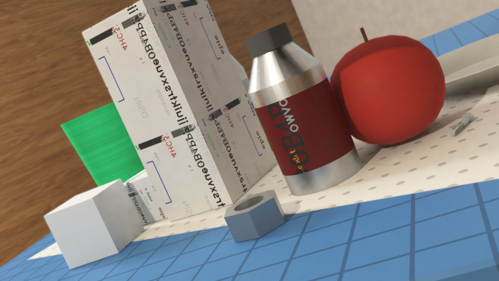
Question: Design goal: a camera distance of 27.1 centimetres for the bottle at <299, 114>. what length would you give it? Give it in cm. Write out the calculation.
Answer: Depth: about 37.9 cm
Opposite edges: (264, 31), (330, 187)
Size in the image = sqrt((330 - 264)^2 + (187 - 31)^2) = 169 px
Focal length: about 590 px
Actual size = depth * size in the image / focal length = 37.9 * 169 / 590 = 10.9 cm
